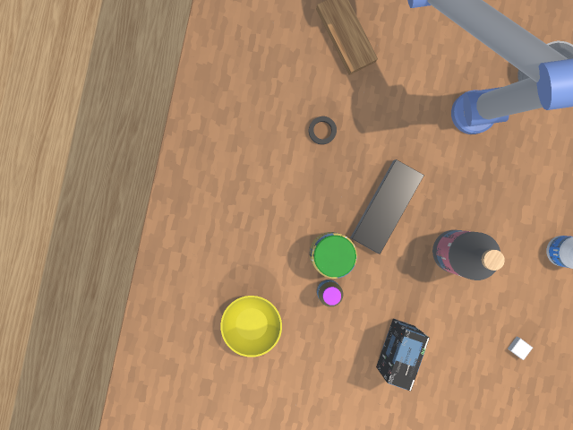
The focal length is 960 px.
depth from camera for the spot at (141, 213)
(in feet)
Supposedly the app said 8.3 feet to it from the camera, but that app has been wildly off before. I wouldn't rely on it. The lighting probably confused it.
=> 7.5 feet
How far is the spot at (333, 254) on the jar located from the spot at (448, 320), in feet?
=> 0.9 feet
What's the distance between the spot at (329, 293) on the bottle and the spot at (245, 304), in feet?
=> 0.6 feet
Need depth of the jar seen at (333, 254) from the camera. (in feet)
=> 5.2 feet
